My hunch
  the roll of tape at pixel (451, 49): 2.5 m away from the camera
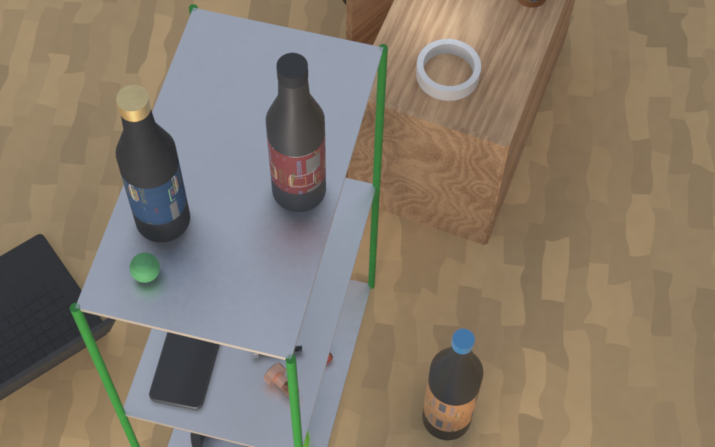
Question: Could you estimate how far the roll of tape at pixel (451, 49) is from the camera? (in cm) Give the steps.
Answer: Physical size ~ 9.5 cm
Edges: (416, 69), (480, 69)
Size in the image = 480 - 416 = 64 px
Focal length ~ 1270 px
Distance from the camera = focal length * physical size / size in the image = 1270 * 9.5 / 64 = 188.5 cm
